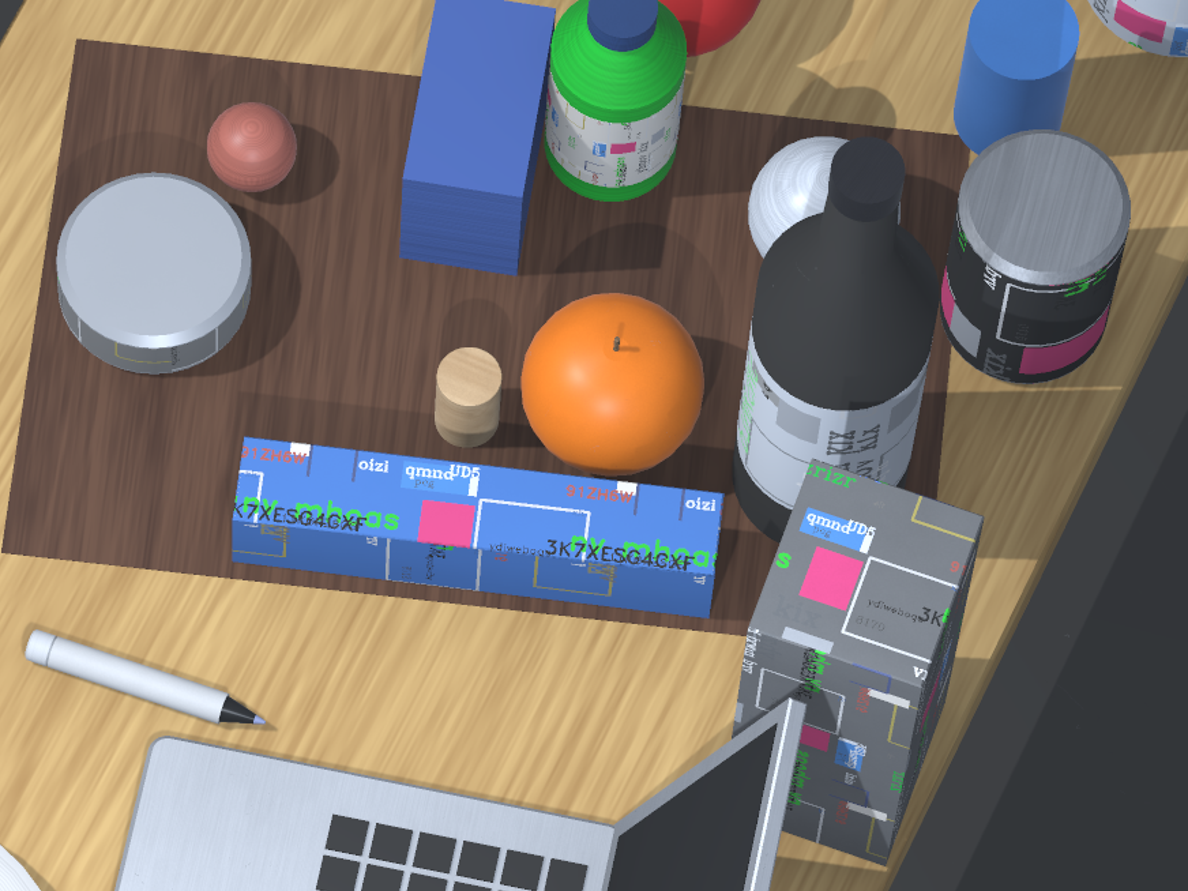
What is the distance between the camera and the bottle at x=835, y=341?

3.28 m

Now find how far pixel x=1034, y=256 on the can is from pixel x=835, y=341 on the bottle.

0.16 m

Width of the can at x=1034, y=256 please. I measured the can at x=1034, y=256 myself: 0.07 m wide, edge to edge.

0.07 m

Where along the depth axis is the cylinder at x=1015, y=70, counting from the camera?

3.33 m

